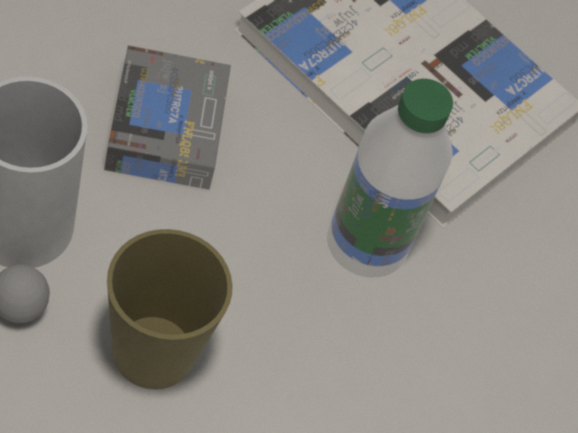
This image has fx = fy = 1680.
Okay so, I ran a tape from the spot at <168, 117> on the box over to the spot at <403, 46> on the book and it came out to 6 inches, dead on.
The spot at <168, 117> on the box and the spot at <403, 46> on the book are 6 inches apart.
